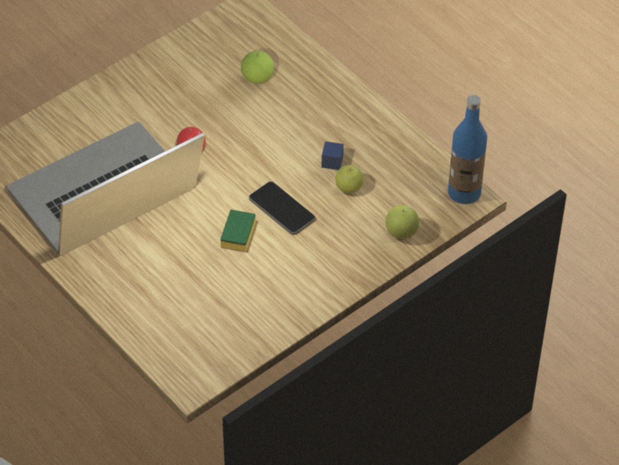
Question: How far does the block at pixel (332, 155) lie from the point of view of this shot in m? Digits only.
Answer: 4.6

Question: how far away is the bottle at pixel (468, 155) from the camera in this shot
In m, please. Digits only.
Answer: 4.4

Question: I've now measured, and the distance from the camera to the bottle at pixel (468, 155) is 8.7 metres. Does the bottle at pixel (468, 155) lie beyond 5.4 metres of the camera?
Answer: Yes

